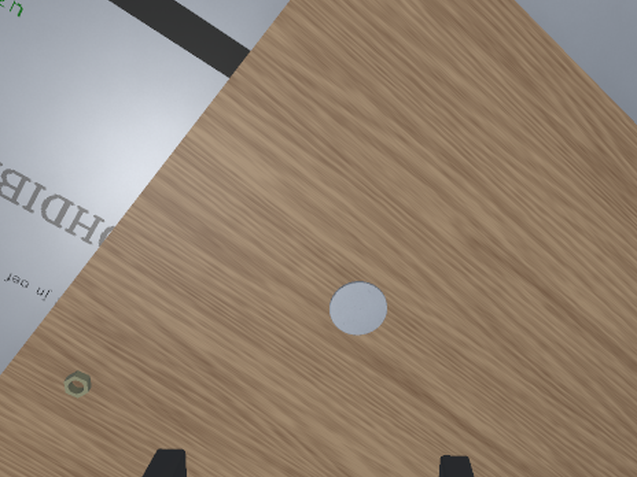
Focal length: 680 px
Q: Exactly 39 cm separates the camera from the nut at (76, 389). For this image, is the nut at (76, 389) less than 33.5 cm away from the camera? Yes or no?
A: No
